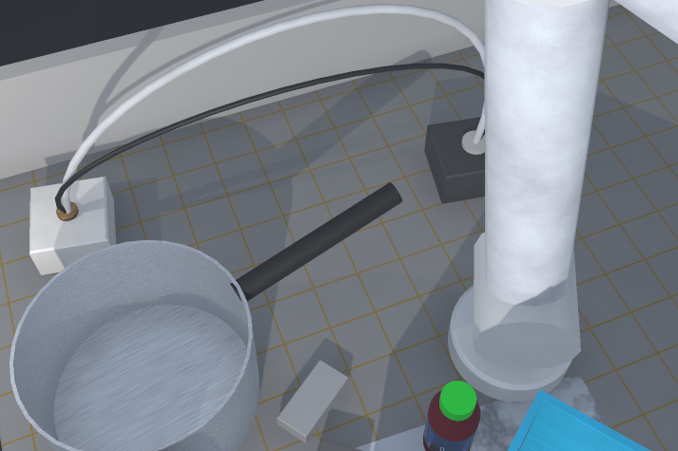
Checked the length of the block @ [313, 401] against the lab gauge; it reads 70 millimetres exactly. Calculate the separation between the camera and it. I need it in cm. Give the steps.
Actual span = 7.0 cm (from the question)
Opposite edges: (290, 432), (335, 368)
Span in pixels = √((335 - 290)² + (432 - 368)²) = 78 px
Focal length ≈ 850 px
Depth = focal length · actual span / span in pixels = 850 · 7.0 / 78 = 76.3 cm
